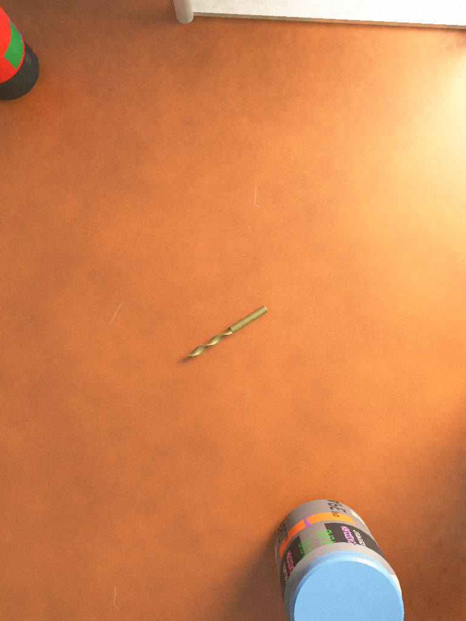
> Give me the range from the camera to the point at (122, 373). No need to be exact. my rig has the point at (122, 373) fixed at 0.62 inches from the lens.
0.62 inches can't be right. It looks like about 23 inches.
